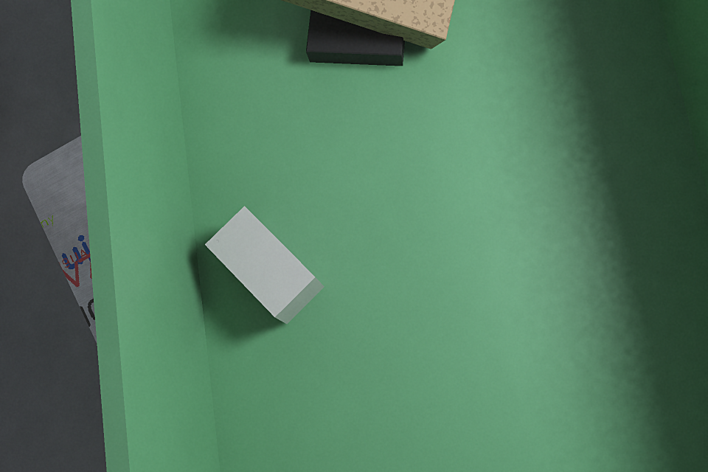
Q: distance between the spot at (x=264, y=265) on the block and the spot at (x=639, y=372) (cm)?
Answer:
26.9 centimetres
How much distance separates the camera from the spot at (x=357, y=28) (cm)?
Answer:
61.4 centimetres
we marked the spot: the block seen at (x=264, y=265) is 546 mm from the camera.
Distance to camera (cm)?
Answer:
54.6 centimetres
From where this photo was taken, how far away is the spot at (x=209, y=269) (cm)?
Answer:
59.4 centimetres
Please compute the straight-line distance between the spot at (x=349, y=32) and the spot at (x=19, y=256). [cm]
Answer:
30.2 centimetres
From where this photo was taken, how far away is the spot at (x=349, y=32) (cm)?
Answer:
60 centimetres
